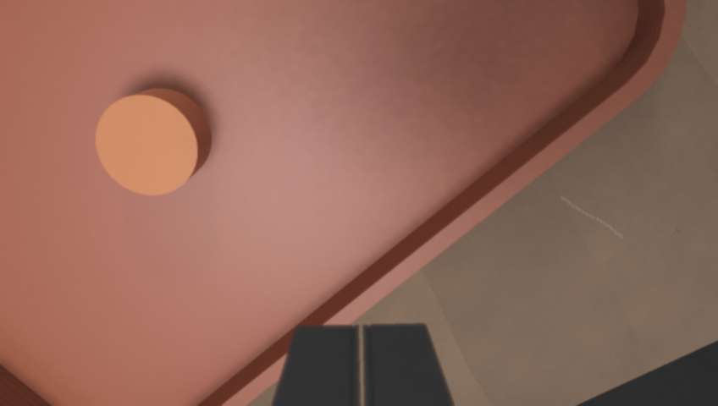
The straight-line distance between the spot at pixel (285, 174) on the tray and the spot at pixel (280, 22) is 2in.
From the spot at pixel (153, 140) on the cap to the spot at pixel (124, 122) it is 0.4in.
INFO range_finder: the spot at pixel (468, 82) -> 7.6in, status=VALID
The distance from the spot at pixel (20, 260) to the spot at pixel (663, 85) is 9.5in.
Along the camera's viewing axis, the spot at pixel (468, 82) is 7.6in out.
